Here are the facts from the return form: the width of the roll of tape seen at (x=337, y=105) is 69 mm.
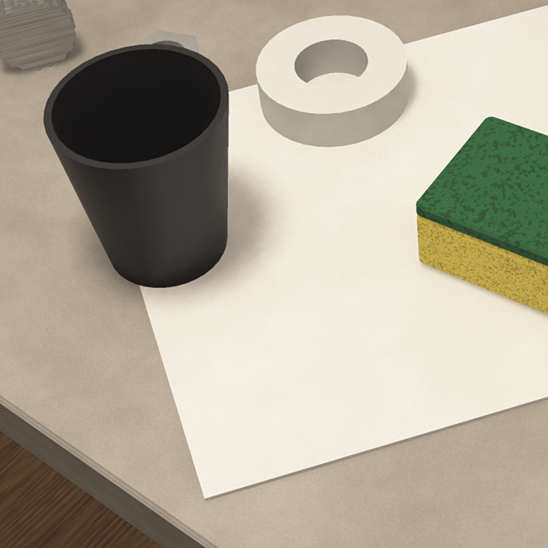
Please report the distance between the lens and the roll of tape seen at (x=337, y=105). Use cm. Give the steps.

Real span ≈ 6.9 cm (given)
Opposite edges: (257, 87), (407, 75)
Apparent span = √((407 - 257)² + (87 - 75)²) = 150 px
Focal length ≈ 1520 px
Depth = focal length × real span / apparent span = 1520 × 6.9 / 150 = 69.9 cm
